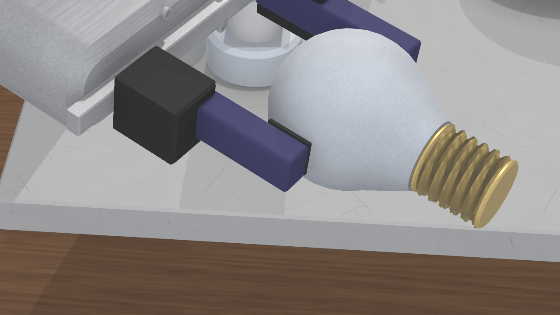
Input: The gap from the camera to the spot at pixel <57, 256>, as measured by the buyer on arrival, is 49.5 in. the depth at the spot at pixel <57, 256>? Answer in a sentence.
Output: The answer is 49.5 in.
